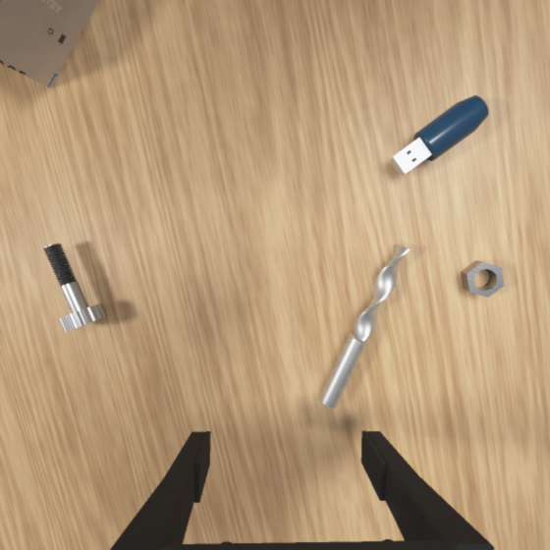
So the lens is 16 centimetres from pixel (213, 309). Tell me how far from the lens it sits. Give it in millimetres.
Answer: Using the given value, 160 millimeters.
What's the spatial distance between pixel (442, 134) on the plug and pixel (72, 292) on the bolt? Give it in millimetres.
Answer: It comes to 173 millimeters.
